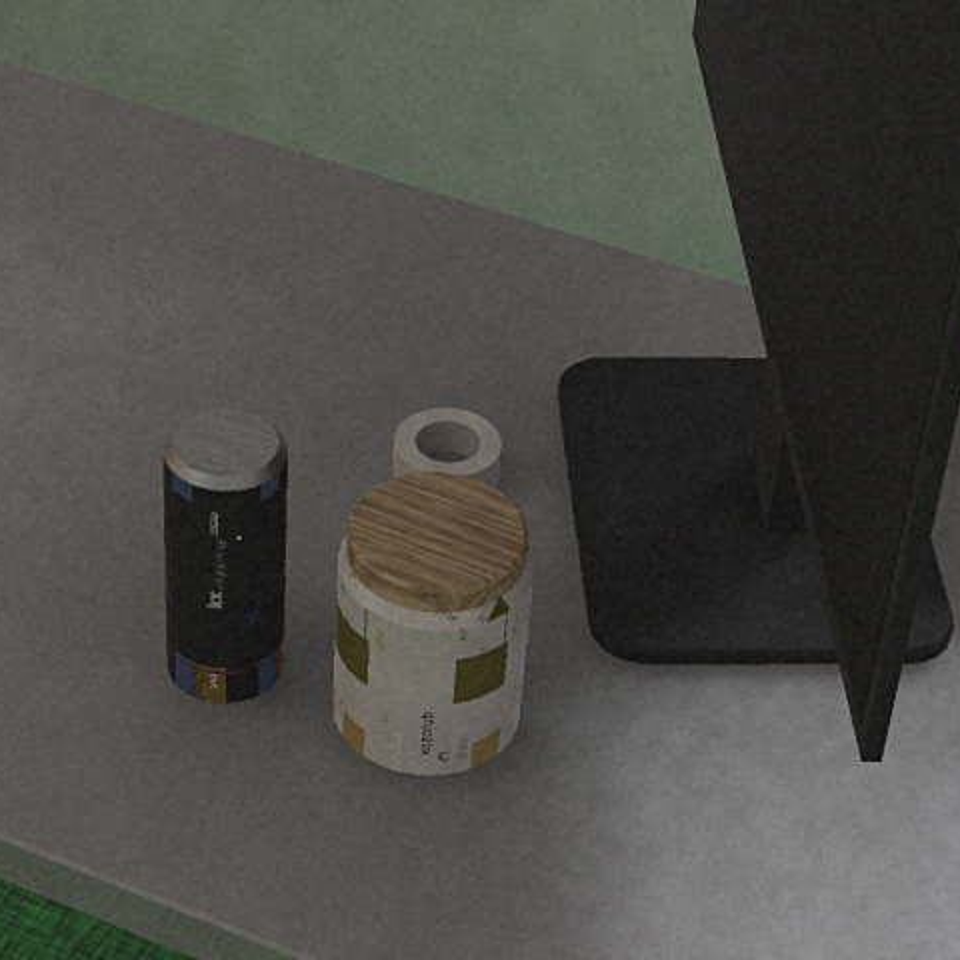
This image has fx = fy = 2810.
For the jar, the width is 8.1 centimeters.
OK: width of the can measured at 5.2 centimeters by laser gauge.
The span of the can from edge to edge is 5.2 centimeters.
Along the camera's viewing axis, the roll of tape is 140.2 centimeters out.
